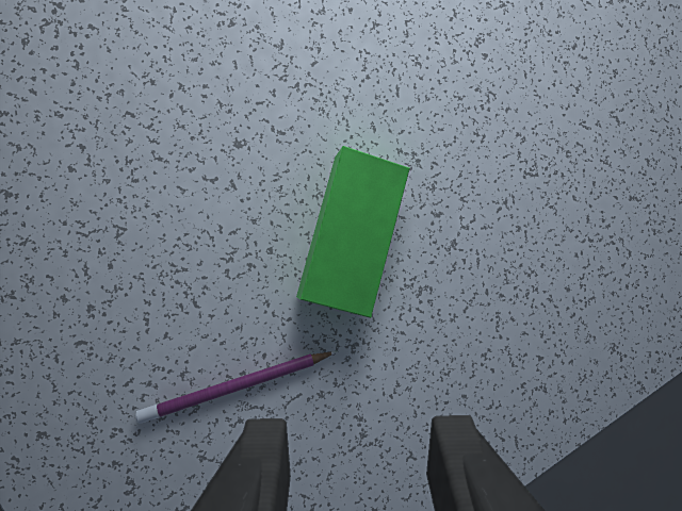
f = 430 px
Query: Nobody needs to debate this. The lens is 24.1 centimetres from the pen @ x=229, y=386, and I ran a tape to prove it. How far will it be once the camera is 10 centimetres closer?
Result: 14.1 centimetres.
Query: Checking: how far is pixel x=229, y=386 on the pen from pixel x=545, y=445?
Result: 20.7 centimetres.
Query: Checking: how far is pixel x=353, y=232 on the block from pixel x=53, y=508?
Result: 21.5 centimetres.
